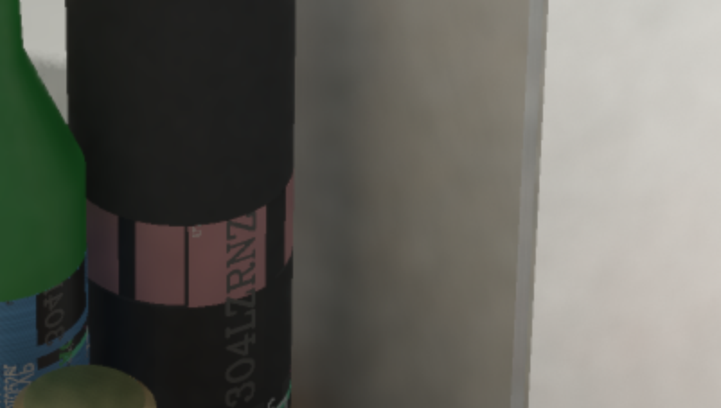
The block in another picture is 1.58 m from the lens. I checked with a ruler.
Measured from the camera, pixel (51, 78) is 2.04 m away.
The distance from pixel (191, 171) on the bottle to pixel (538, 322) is 0.15 m.
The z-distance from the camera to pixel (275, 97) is 1.65 m.
